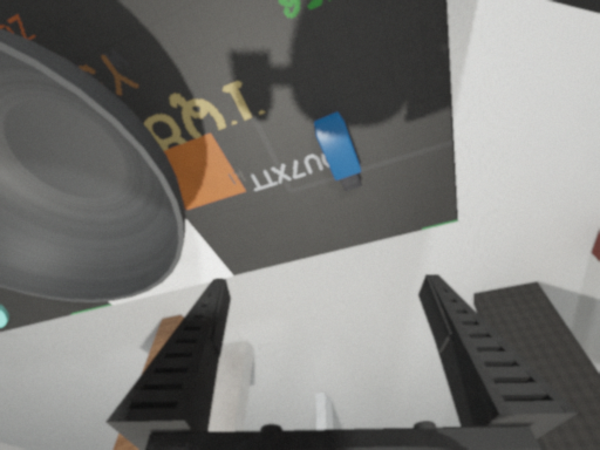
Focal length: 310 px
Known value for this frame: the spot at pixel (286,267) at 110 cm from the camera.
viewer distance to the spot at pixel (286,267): 110 cm.
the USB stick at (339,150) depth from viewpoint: 15 cm.
